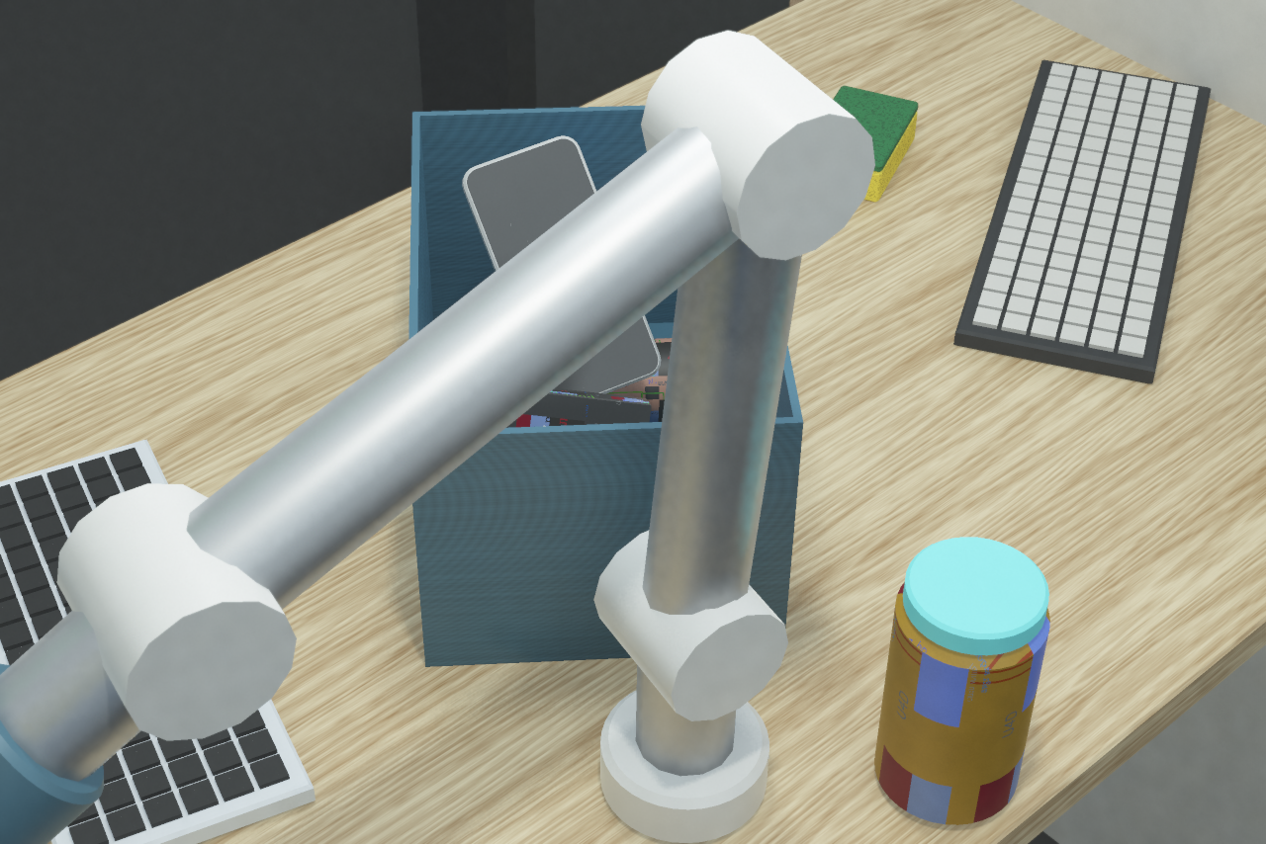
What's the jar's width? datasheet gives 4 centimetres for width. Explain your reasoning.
Physical size = 4.0 cm (from the question)
So the width is 4.0 cm.
